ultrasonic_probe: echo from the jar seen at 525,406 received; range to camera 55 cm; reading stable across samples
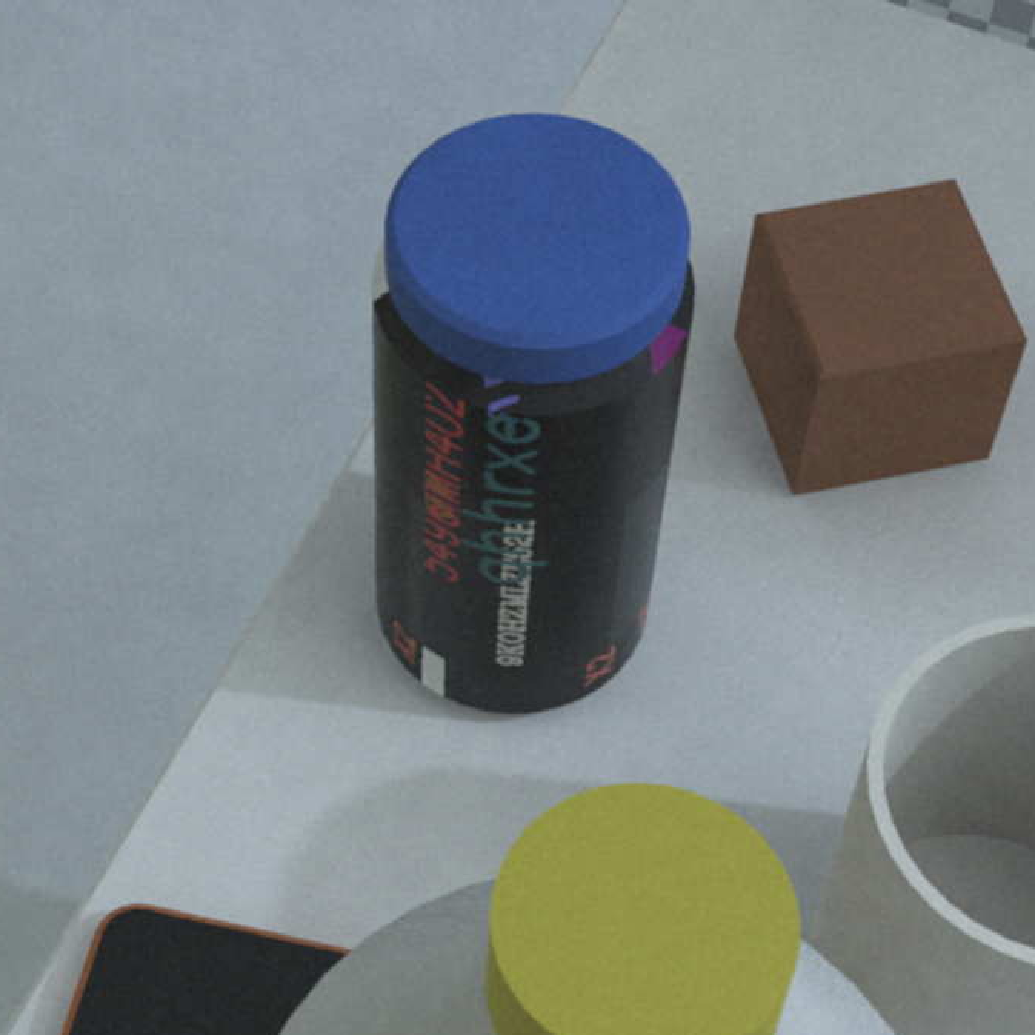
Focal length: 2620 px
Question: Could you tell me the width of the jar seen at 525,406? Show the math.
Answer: Depth ≈ 55.0 cm (your figure)
Edges: (374, 412), (677, 412)
Span in pixels = 677 - 374 = 303 px
Real span = depth · span in pixels / focal length = 55.0 · 303 / 2620 = 6.4 cm
